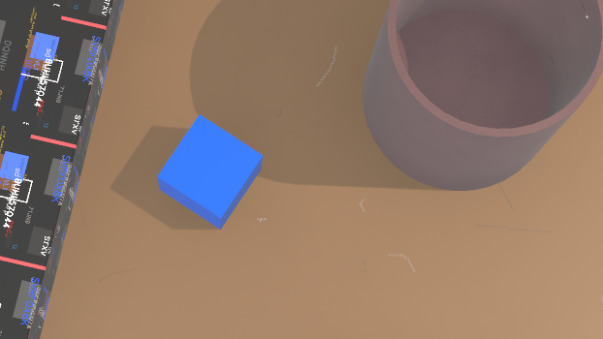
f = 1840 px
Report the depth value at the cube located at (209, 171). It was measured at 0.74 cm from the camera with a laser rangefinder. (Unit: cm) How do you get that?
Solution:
0.74 cm can't be right, so I'll go by the picture.
Real size: about 3.2 cm
Opposite edges: (176, 149), (243, 194)
Size in the image = sqrt((243 - 176)^2 + (194 - 149)^2) = 81 px
Depth = focal length * real size / size in the image = 1840 * 3.2 / 81 = 72.7 cm
